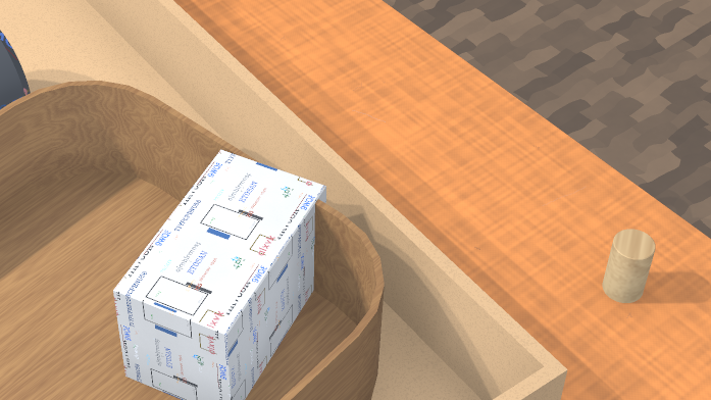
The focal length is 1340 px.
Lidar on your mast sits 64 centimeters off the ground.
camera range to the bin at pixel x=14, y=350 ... 77.9 centimeters
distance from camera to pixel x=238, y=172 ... 77.7 centimeters
